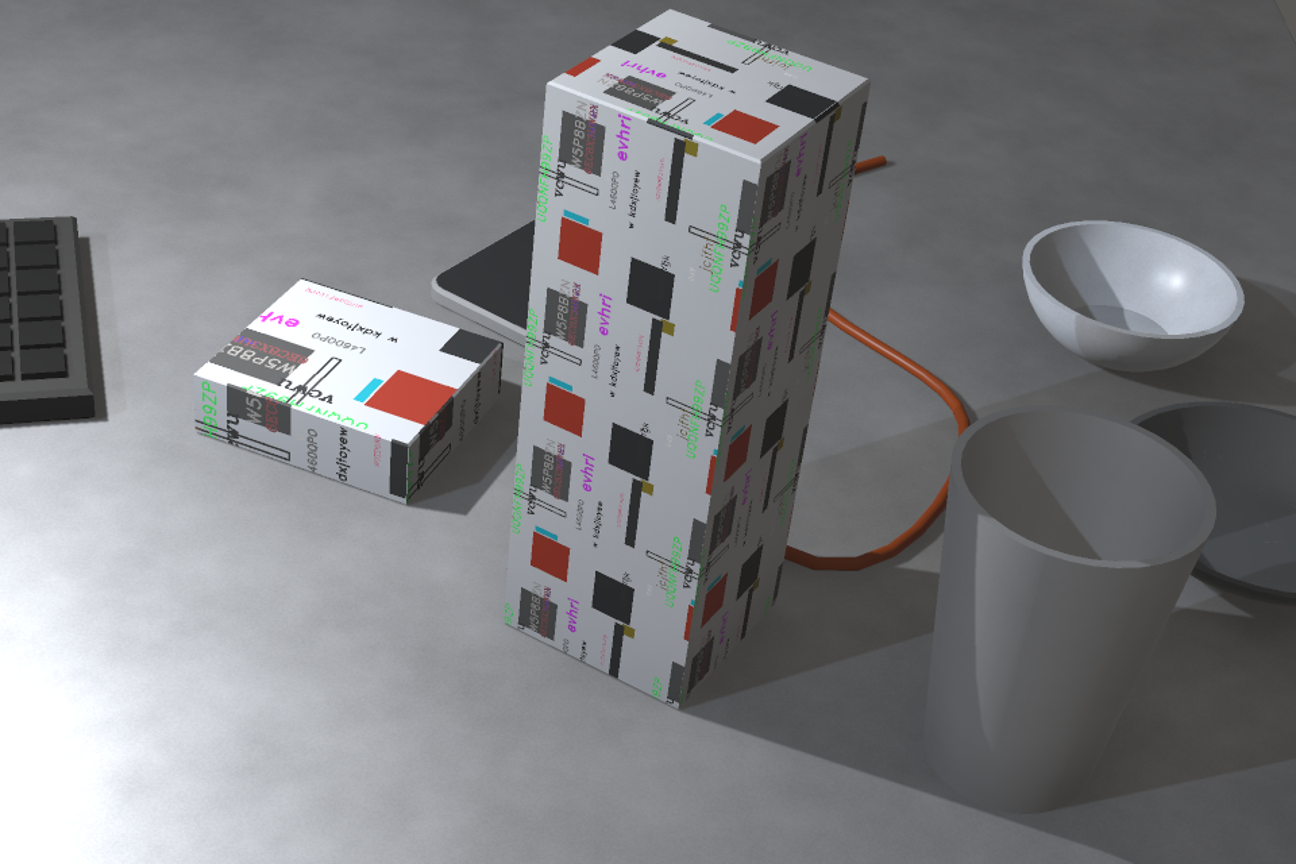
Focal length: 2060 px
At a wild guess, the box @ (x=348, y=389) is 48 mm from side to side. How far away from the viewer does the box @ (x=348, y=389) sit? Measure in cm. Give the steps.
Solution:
Real span ≈ 9.7 cm
Edges: (225, 347), (471, 429)
Span in pixels = √((471 - 225)² + (429 - 347)²) = 259 px
Distance from the camera = focal length × real span / span in pixels = 2060 × 9.7 / 259 = 77.2 cm
